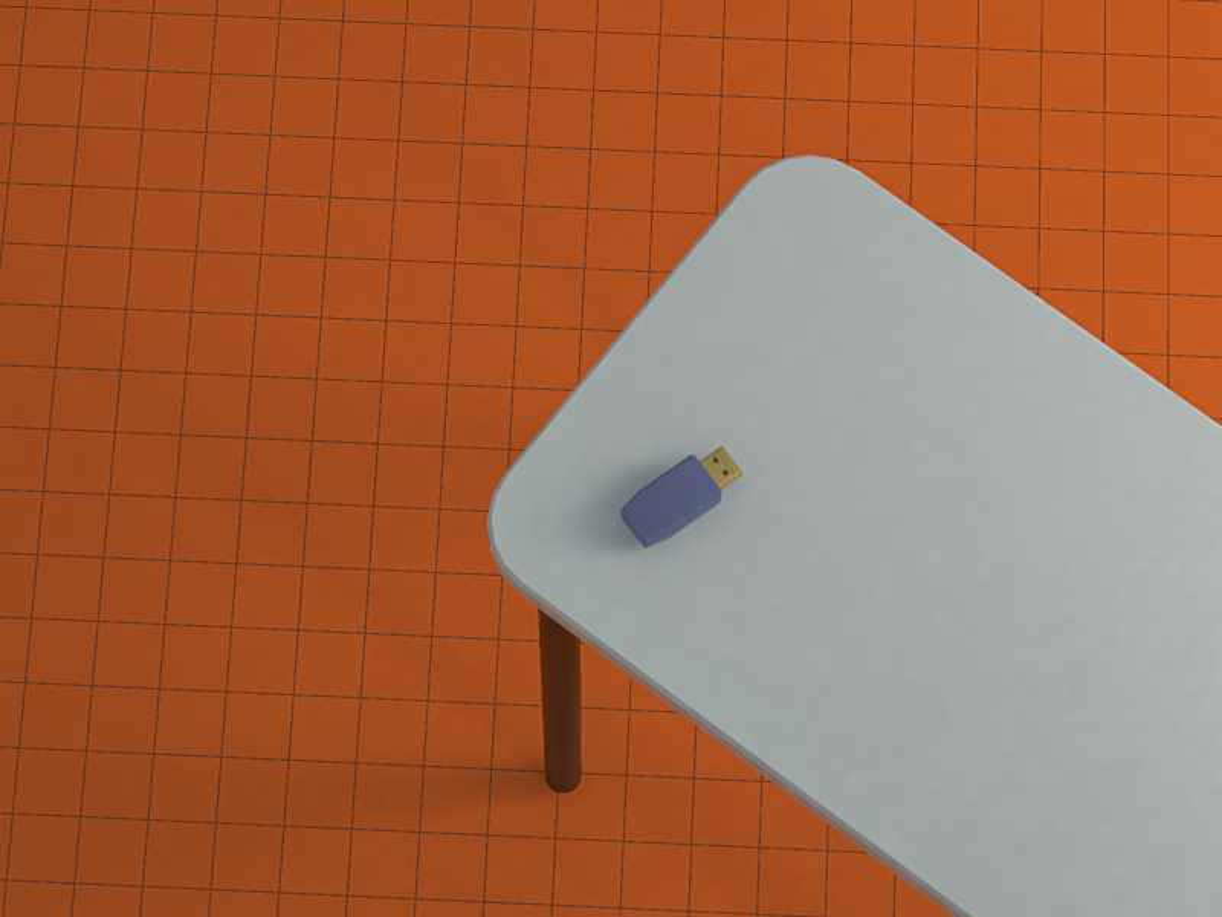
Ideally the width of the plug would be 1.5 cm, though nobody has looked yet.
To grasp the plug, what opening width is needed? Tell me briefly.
The width of the plug is 1.3 cm.
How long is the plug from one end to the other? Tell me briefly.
The span of the plug along its longest direction is 2.8 cm.
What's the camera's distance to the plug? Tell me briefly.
The z-distance from the camera to the plug is 90.9 cm.
